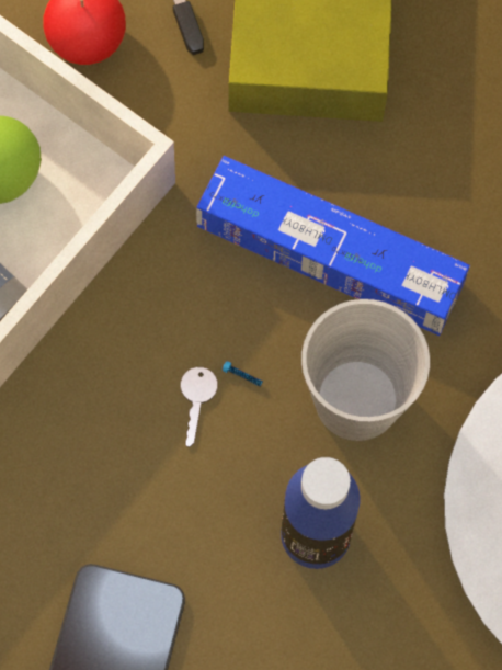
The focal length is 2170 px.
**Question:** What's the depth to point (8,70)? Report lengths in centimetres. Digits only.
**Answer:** 160

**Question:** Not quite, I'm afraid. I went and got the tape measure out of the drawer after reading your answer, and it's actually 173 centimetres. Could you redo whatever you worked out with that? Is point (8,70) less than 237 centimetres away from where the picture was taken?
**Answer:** Yes.

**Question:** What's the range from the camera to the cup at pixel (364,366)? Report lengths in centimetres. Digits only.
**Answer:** 166

